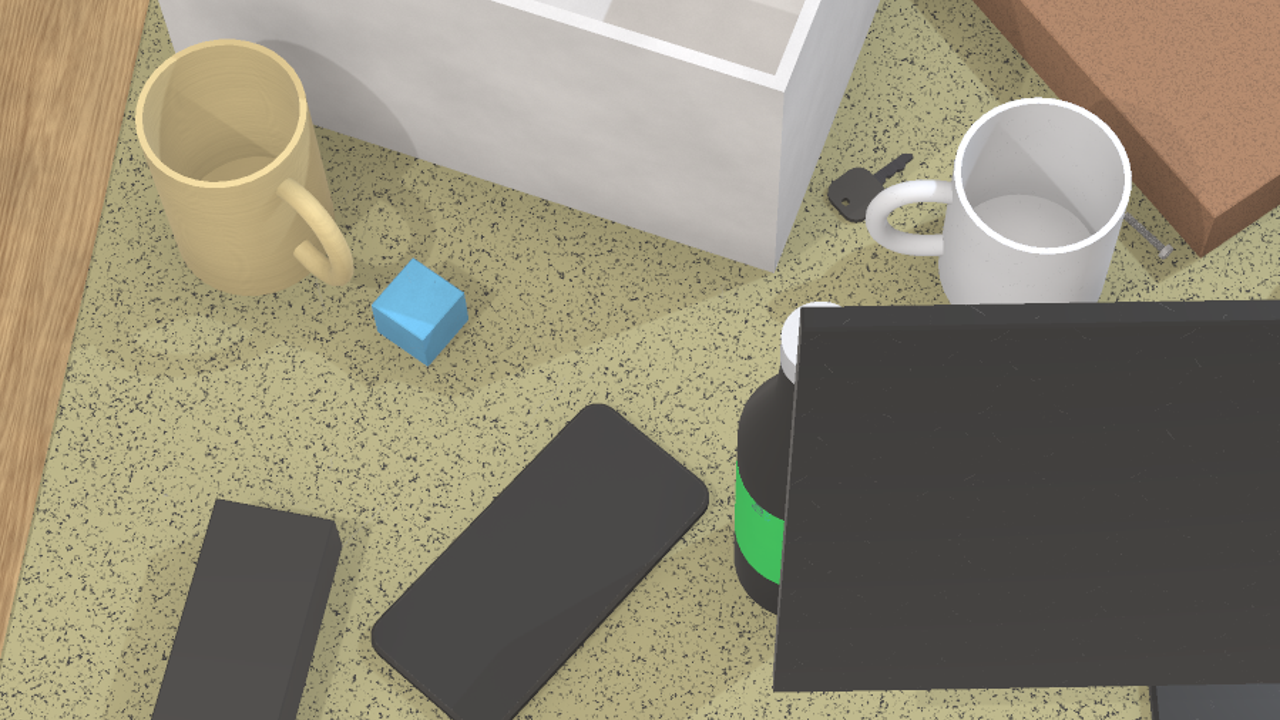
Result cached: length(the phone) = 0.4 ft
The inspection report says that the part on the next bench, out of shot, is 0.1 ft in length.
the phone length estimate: 0.4 ft
